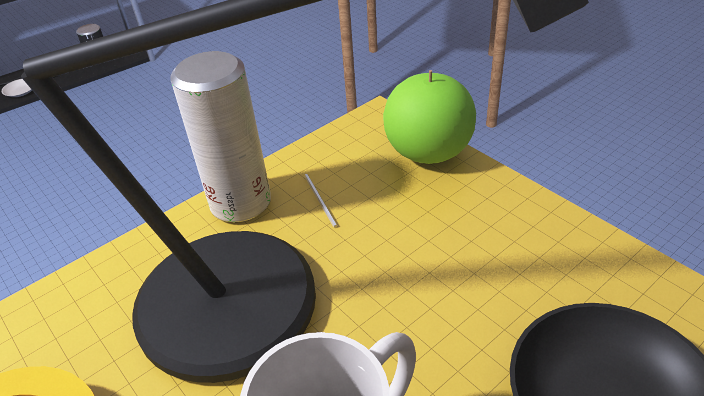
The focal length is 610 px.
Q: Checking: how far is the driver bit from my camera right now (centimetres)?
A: Estimated at 51.5 centimeters.
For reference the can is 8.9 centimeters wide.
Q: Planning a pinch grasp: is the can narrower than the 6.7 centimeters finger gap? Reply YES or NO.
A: NO
